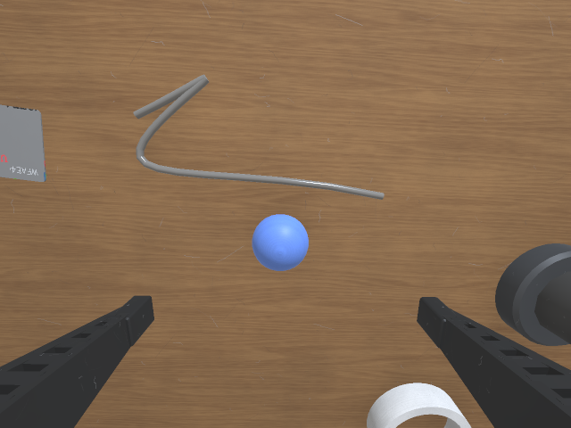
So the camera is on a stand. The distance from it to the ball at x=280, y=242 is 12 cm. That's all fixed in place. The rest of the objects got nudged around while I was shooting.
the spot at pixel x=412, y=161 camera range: 14.3 cm
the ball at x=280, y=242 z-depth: 12 cm
